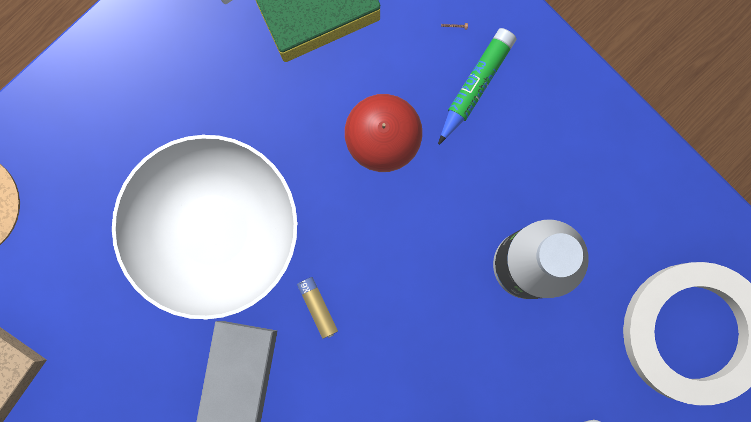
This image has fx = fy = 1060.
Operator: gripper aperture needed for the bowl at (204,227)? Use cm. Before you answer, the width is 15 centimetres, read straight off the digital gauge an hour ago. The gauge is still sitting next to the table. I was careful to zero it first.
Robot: 15 centimetres
